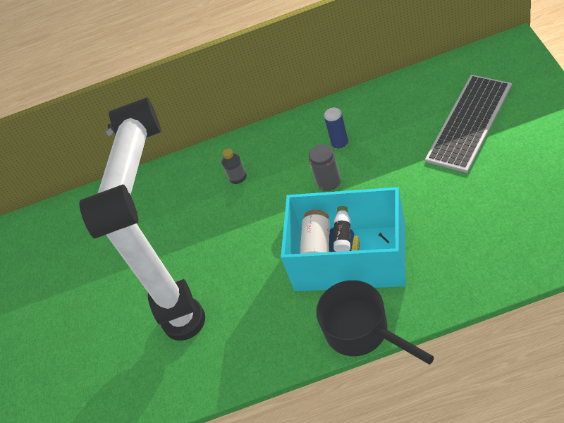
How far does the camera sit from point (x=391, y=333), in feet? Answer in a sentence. The depth of point (x=391, y=333) is 6.4ft.
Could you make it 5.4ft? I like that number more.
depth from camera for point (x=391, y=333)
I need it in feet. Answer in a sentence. Point (x=391, y=333) has a depth from the camera of 6.4ft.
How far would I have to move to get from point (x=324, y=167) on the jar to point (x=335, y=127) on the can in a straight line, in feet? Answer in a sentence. The distance from point (x=324, y=167) on the jar to point (x=335, y=127) on the can is 0.5ft.
